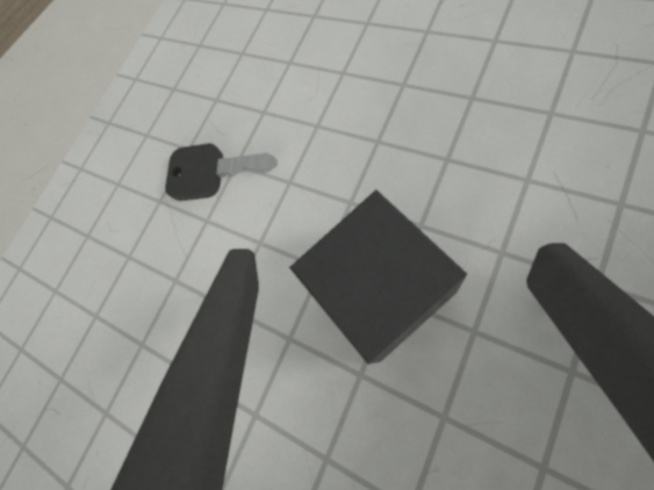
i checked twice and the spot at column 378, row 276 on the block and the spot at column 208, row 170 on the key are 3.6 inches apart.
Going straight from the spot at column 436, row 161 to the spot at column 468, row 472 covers 3.7 inches.
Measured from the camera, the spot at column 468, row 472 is 4 inches away.
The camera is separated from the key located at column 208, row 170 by 5.8 inches.
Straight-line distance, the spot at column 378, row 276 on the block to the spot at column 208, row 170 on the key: 3.6 inches.
